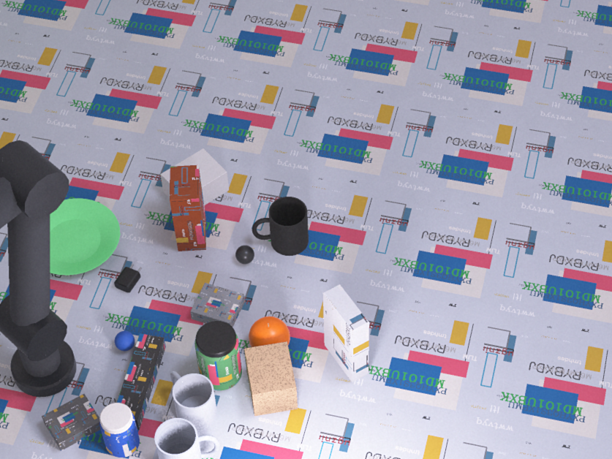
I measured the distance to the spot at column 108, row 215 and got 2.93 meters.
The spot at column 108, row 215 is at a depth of 2.93 meters.
